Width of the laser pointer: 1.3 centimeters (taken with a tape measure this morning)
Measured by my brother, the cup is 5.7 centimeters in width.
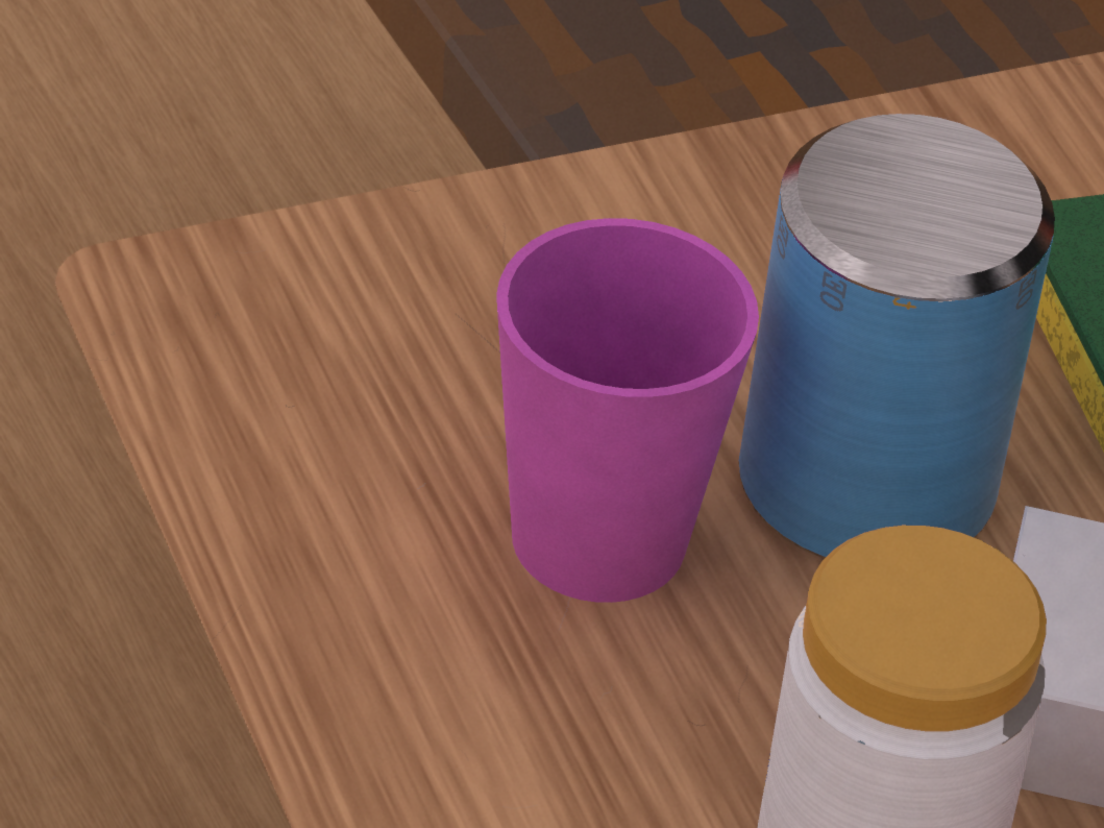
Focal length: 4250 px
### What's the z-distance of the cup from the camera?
103.5 centimeters.

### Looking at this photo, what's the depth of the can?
103.9 centimeters.

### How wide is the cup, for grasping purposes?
5.7 centimeters.

